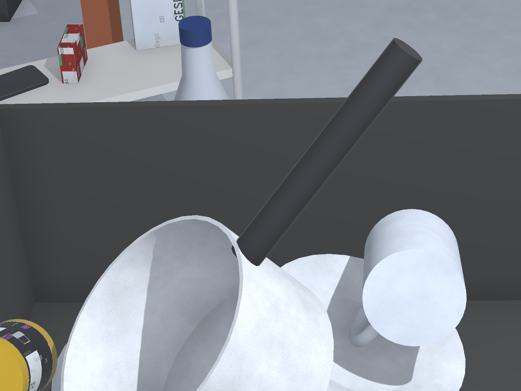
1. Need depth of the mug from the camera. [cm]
96.7 cm
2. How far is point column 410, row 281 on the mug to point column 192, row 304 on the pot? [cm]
16.5 cm
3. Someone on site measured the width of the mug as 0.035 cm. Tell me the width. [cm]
0.035 cm can't be right. It looks like about 7.8 cm.
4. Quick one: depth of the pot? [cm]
96.2 cm
